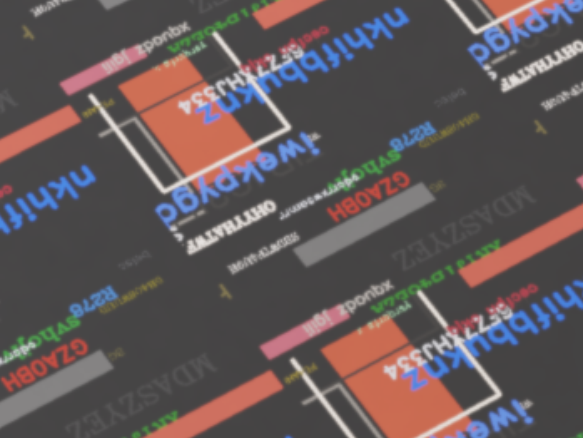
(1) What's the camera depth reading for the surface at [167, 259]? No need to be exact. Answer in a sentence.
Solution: I'd estimate 68 centimetres.
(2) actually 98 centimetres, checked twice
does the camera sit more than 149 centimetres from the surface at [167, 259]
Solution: no
